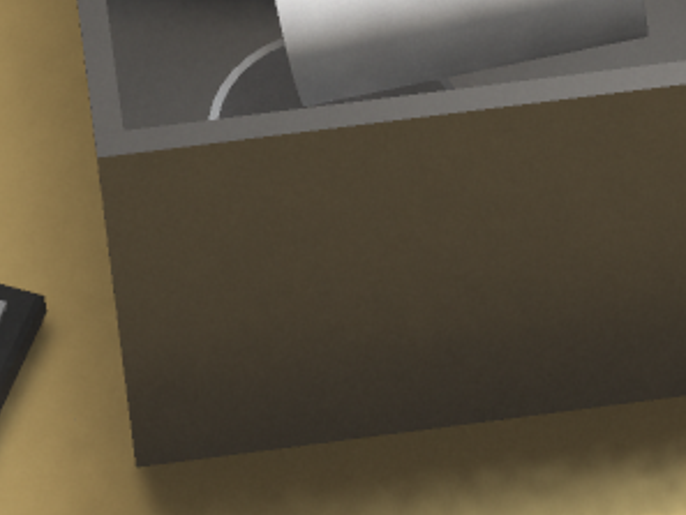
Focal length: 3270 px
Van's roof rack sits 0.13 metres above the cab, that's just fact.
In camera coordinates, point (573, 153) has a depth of 0.977 metres.
